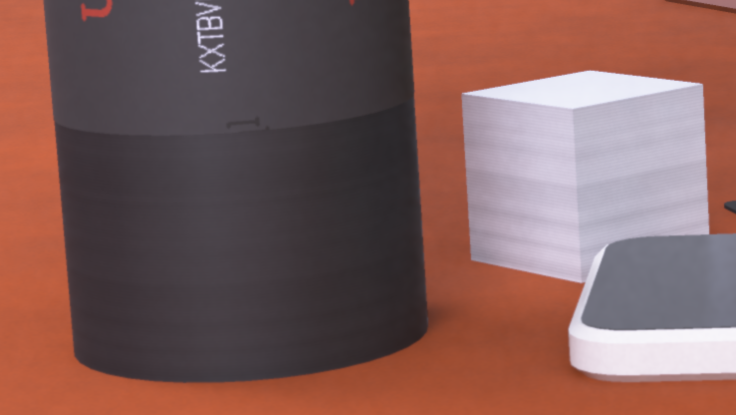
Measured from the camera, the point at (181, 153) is 17.6 in away.
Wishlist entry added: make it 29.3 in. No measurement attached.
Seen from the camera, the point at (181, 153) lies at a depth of 17.6 in.
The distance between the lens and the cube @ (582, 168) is 19.8 in.
